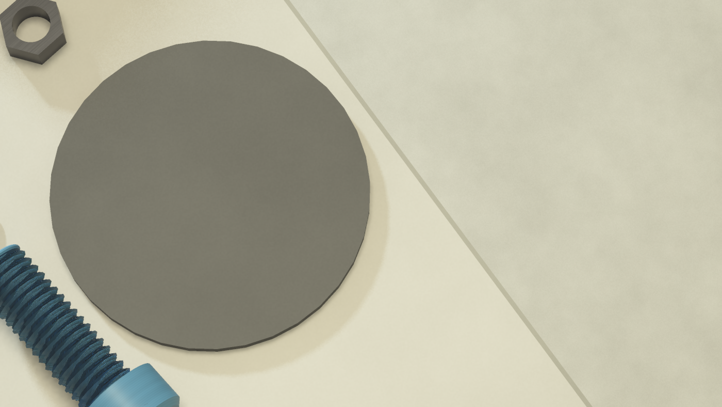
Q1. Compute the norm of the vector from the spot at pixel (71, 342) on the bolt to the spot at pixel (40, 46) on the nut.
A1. ~10.4 centimetres.

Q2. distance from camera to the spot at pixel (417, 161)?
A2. ~136.5 centimetres.

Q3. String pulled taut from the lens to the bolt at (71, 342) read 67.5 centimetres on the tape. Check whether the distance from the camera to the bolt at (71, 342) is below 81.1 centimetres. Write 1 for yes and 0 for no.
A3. 1

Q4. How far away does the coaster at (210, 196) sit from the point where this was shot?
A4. ~70.8 centimetres.

